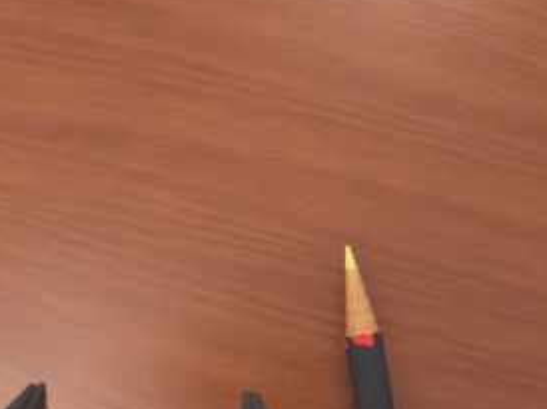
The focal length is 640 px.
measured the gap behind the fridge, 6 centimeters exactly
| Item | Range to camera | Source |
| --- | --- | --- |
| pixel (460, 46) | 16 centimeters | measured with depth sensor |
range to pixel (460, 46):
16 centimeters
